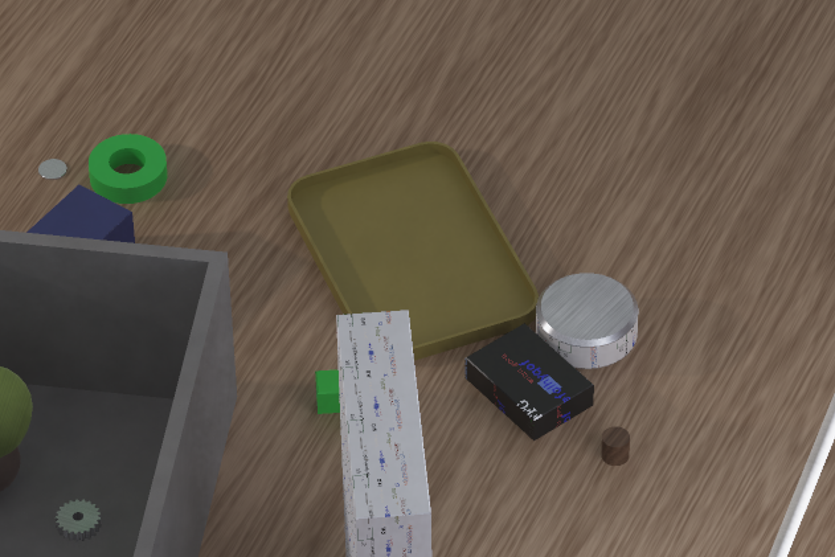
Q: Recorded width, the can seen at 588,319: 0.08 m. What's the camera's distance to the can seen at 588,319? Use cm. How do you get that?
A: True span ≈ 8.0 cm, as given
Endpoints: (536, 320), (637, 320)
Span in pixels = 637 - 536 = 101 px
Focal length ≈ 4200 px
Distance from the camera = focal length * true span / span in pixels = 4200 * 8.0 / 101 = 332.7 cm
